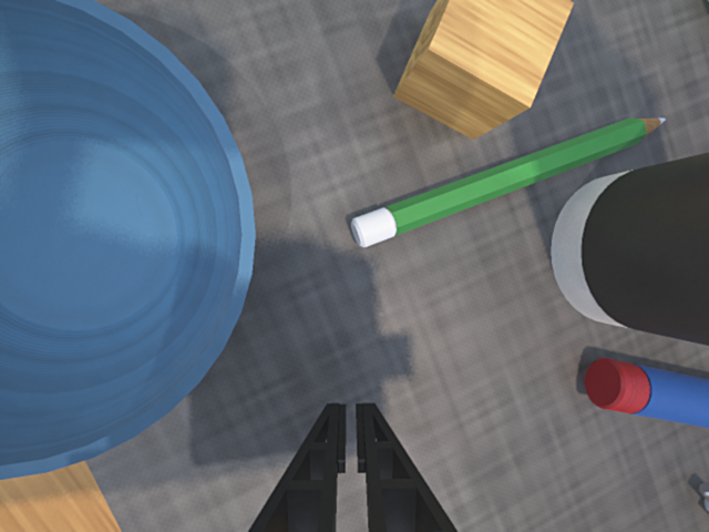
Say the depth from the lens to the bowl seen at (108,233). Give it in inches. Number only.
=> 4.6
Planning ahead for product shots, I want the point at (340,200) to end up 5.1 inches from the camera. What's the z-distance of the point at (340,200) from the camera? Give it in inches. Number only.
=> 5.2
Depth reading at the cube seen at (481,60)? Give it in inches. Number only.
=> 4.2
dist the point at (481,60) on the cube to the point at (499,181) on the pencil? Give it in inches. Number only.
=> 1.6
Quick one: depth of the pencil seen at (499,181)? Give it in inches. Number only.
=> 5.3
